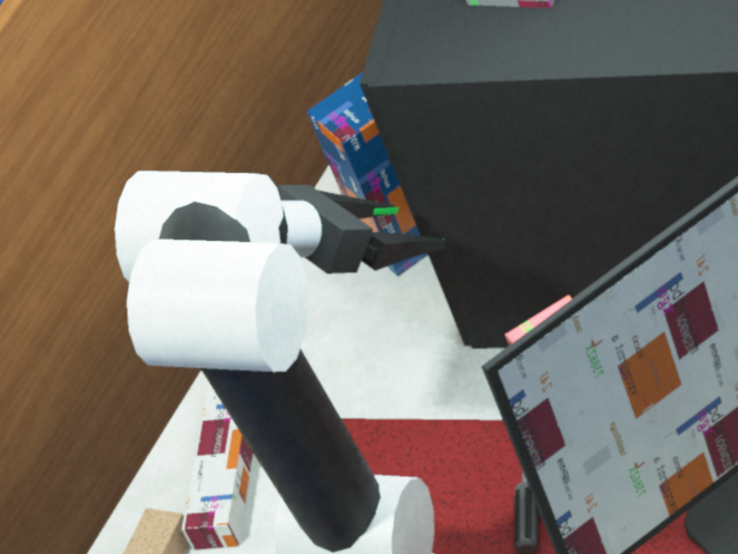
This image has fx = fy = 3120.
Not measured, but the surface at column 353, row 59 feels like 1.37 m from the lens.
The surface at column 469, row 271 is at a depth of 3.07 m.
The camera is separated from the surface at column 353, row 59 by 3.61 m.
